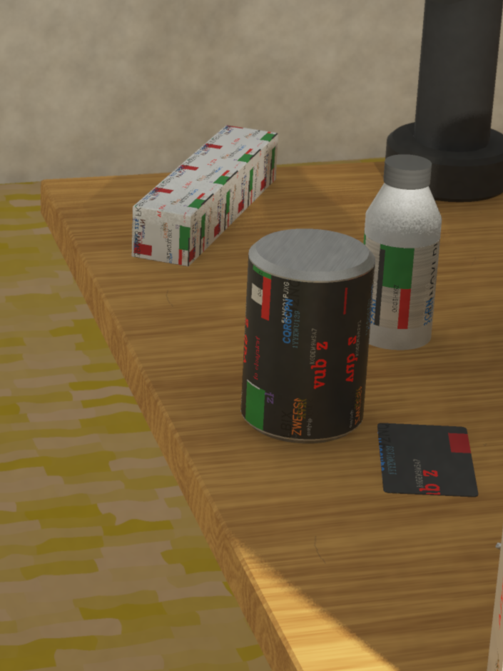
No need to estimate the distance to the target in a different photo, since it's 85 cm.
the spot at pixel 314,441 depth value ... 120.7 cm.
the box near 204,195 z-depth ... 146.5 cm.
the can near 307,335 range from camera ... 117.6 cm.
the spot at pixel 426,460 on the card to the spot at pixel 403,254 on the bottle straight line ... 16.7 cm.
